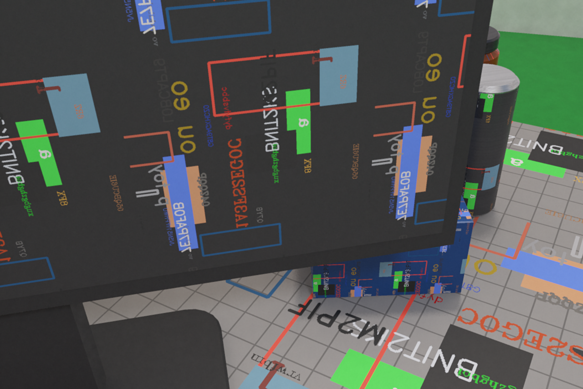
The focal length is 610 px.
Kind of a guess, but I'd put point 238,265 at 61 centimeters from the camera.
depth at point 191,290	50.3 centimeters.
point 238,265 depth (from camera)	34.2 centimeters.
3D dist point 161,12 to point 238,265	14.7 centimeters.
